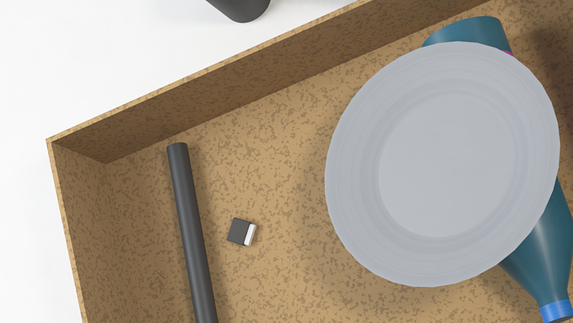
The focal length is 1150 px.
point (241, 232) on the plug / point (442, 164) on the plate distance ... 10.8 inches
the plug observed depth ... 51 inches
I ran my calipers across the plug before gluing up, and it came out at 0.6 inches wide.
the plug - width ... 0.6 inches
